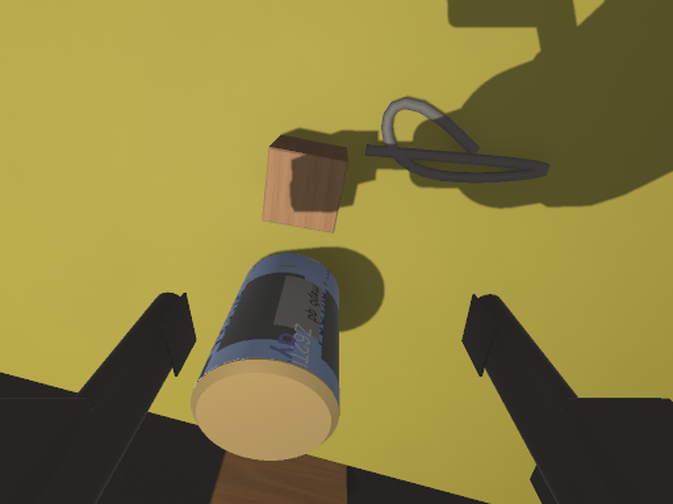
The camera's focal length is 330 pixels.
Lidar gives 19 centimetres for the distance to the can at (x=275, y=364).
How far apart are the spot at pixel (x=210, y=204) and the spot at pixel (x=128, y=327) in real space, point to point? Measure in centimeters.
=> about 17.7 centimetres
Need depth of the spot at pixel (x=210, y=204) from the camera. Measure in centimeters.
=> about 28.8 centimetres
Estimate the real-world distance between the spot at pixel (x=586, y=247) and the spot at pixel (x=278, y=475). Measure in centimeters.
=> about 203.5 centimetres
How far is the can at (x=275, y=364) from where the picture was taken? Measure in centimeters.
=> 19 centimetres
